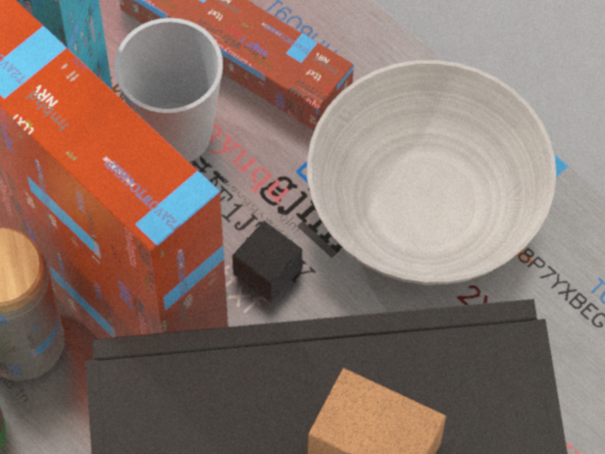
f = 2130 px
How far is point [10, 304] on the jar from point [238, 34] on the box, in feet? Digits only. 1
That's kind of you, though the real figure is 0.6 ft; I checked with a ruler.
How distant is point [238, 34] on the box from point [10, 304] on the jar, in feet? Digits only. 0.6
